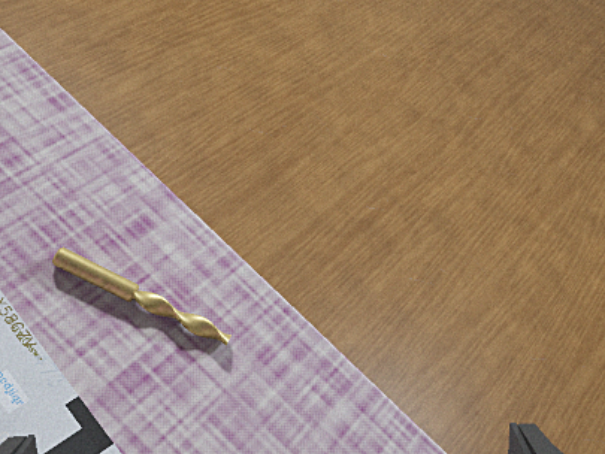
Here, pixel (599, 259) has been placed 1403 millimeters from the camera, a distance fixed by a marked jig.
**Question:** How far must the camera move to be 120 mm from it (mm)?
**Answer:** 1283

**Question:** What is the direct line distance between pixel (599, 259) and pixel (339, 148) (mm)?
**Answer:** 565

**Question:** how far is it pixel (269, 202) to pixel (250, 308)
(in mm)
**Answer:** 930

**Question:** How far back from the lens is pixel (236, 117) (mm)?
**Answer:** 1279

